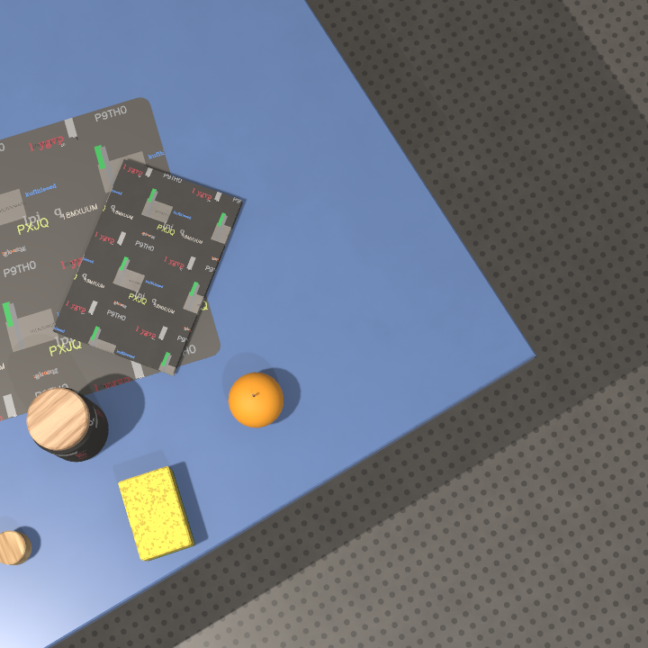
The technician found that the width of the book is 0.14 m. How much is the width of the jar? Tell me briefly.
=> 0.07 m
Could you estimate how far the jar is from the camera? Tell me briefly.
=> Depth: 1.31 m.
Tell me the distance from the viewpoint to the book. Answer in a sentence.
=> That's 1.43 m.
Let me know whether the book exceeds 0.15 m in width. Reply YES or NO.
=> NO
